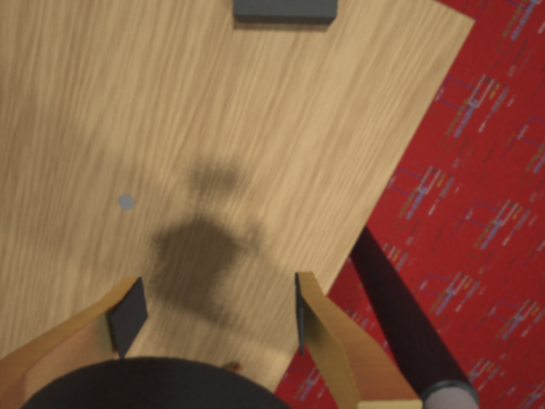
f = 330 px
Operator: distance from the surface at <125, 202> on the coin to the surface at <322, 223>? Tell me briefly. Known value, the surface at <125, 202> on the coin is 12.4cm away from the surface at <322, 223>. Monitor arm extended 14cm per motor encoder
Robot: It comes to 12.4cm.
